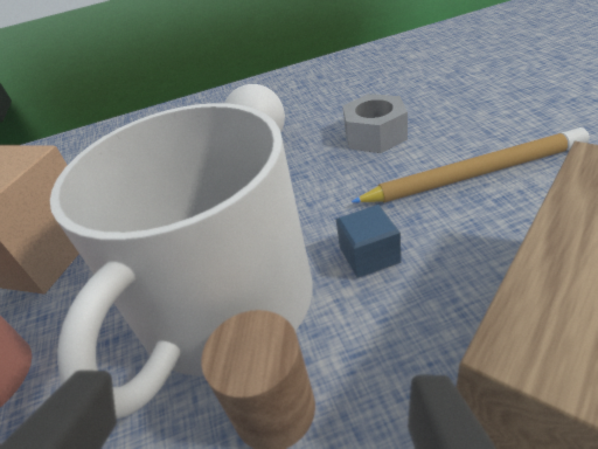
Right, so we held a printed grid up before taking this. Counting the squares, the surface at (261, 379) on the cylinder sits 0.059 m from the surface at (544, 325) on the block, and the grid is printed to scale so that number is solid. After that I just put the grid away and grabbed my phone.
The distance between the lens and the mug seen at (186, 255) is 0.102 m.
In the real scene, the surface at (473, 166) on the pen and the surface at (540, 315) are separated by 0.105 m, point to point.
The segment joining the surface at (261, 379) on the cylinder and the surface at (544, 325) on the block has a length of 0.059 m.
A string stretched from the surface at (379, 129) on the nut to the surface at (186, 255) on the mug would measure 0.127 m.
